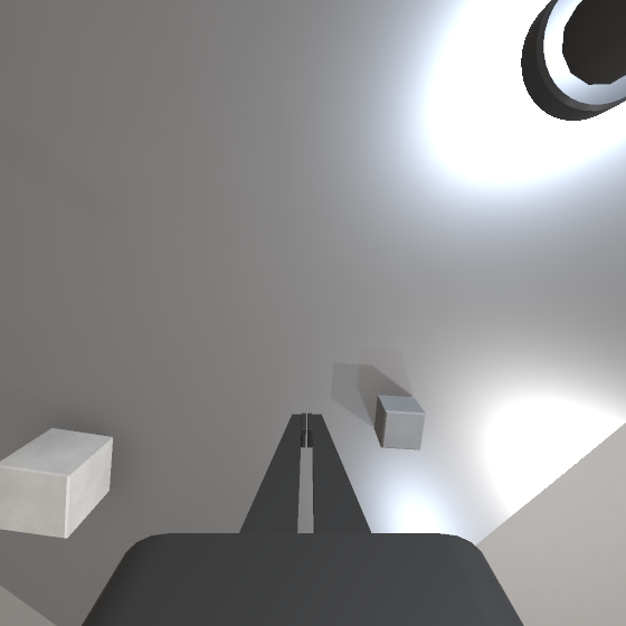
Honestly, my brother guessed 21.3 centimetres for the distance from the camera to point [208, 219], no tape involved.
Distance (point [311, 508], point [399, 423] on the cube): 12.9 centimetres
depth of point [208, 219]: 26.1 centimetres
